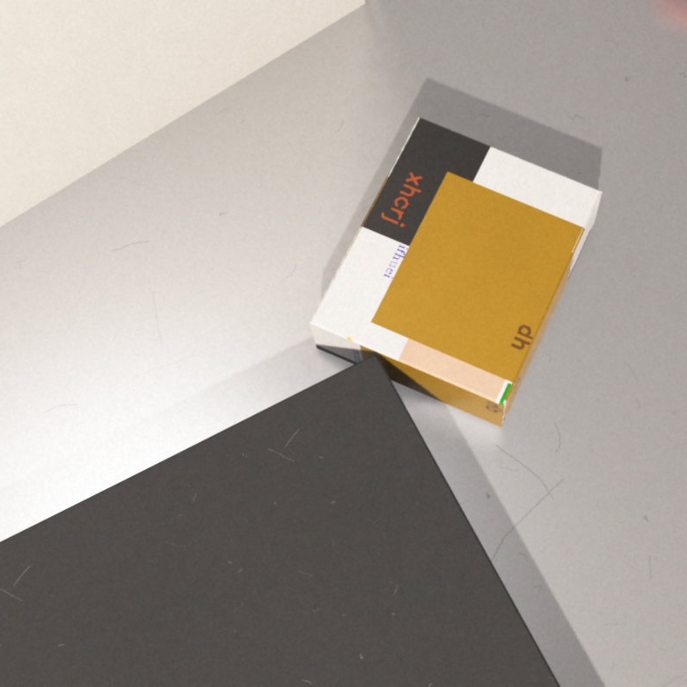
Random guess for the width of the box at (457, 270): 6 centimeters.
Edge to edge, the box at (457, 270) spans 8 centimeters.
